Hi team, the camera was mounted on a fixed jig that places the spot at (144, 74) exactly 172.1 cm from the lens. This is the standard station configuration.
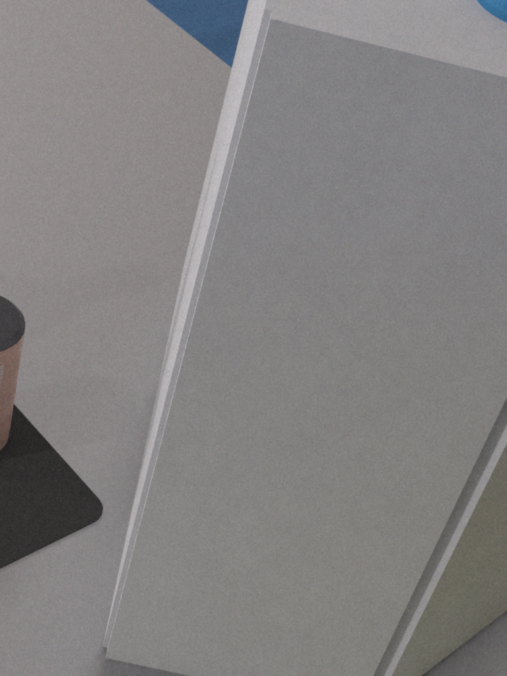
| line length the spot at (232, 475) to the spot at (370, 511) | 9.8 cm |
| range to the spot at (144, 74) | 172.1 cm |
